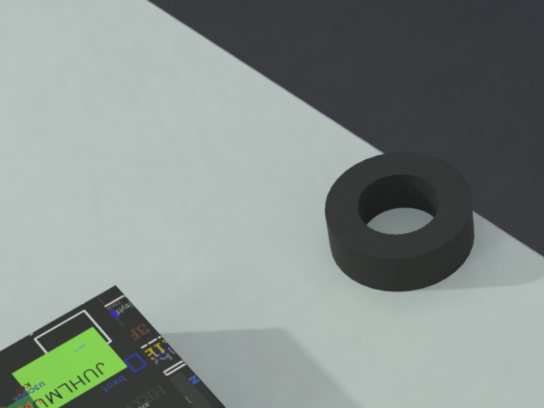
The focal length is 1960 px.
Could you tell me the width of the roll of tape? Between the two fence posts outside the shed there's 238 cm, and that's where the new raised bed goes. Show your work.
Depth ≈ 75.3 cm
Edge pixels: (327, 227), (472, 216)
Apparent size = √((472 - 327)² + (227 - 216)²) = 145 px
Physical size = depth · apparent size / focal length = 75.3 · 145 / 1960 = 5.6 cm
